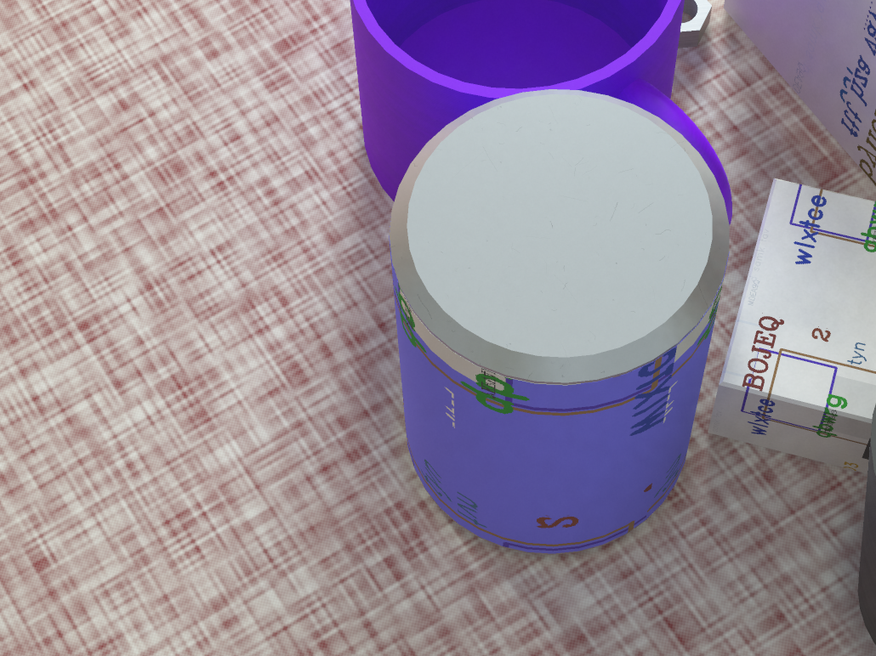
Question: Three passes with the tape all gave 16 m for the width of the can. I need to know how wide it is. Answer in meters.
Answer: About 0.073 m, going by the photo. Is 16 m a typo?

